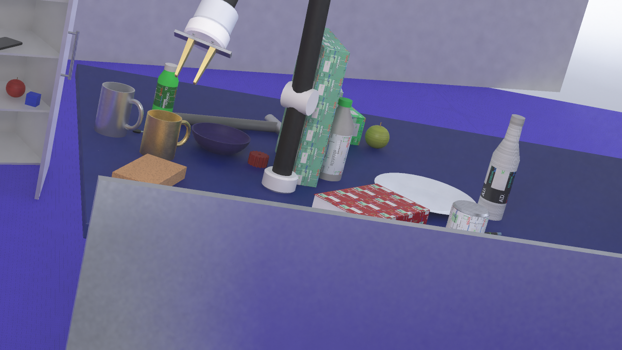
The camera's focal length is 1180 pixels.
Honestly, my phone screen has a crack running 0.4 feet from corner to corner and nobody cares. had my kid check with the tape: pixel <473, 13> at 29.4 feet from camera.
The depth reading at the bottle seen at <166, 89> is 11.2 feet.
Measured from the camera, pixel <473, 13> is 29.4 feet away.
